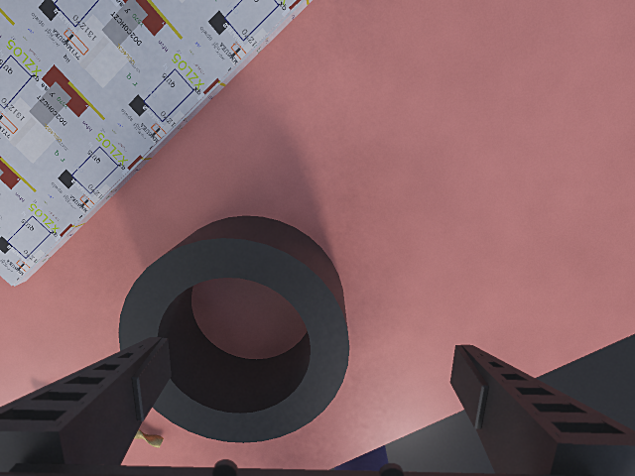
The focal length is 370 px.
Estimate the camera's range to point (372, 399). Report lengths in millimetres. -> 245 mm
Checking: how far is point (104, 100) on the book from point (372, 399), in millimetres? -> 236 mm
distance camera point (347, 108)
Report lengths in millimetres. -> 196 mm
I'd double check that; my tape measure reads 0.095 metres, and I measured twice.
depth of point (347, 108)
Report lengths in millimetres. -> 95 mm
